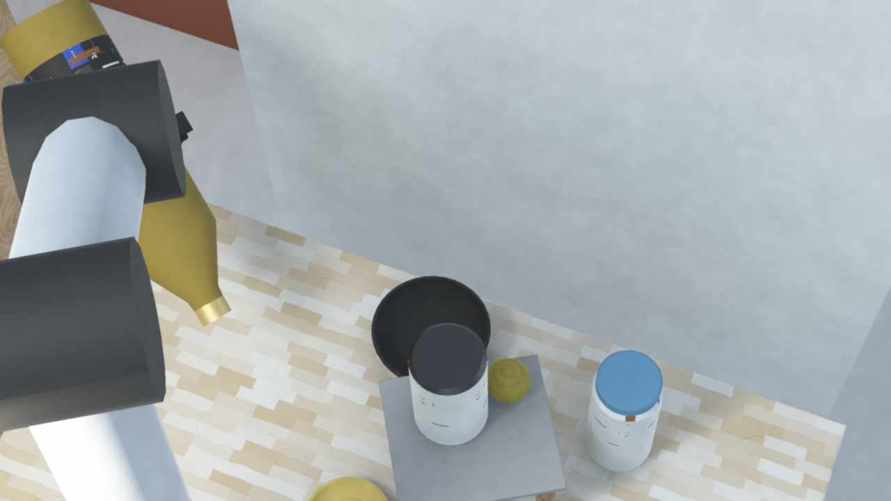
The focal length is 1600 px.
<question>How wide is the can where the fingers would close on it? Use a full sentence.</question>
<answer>The span of the can from edge to edge is 0.06 meters.</answer>
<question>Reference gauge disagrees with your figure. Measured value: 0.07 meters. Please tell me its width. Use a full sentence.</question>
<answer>The true width of the can is 0.07 meters.</answer>
